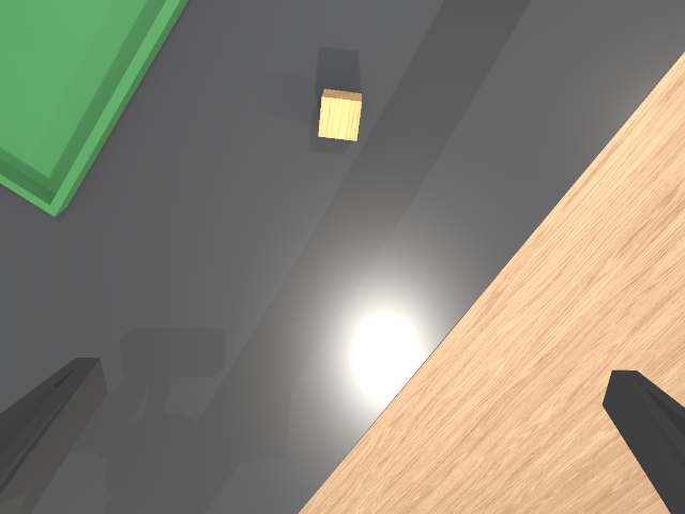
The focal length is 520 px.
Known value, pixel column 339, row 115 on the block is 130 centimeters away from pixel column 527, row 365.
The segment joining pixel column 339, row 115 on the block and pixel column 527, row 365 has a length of 130 centimeters.
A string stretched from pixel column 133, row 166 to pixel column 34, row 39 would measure 8.9 centimeters.
